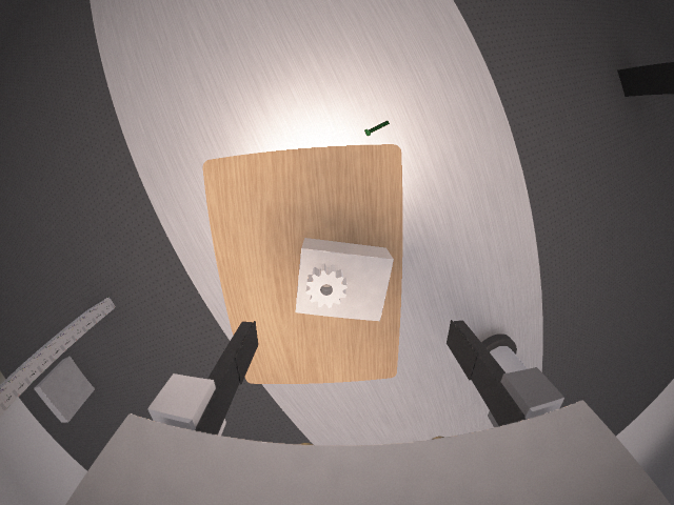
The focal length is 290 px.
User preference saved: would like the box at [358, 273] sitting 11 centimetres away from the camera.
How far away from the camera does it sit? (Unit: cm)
Roughly 33.7 centimetres
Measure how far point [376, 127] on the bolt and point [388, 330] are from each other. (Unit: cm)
Roughly 28.8 centimetres
